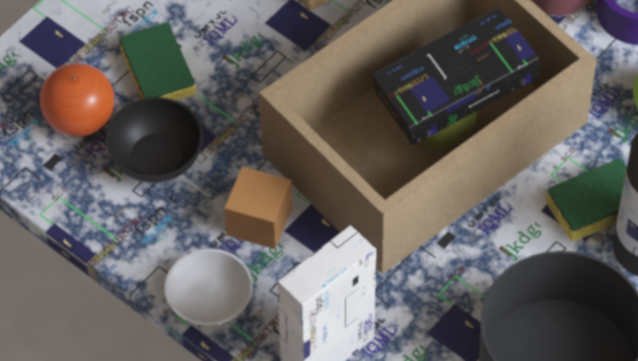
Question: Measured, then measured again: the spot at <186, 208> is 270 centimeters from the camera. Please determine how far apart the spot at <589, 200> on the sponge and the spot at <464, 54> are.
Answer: 20 centimeters

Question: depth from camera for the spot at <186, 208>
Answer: 270 centimeters

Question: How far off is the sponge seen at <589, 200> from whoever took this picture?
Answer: 267 centimeters

